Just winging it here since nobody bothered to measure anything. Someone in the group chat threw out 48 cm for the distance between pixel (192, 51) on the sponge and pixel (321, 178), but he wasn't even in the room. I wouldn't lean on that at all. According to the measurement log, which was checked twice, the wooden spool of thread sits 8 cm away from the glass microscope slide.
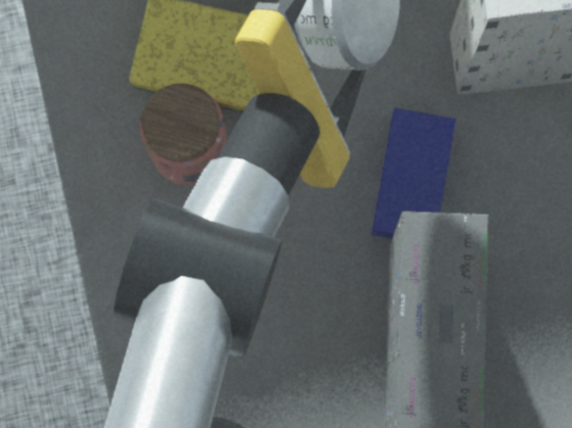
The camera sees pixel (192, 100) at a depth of 158 cm.
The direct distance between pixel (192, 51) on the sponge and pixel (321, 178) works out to 37 cm.
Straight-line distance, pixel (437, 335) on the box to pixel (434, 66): 32 cm.
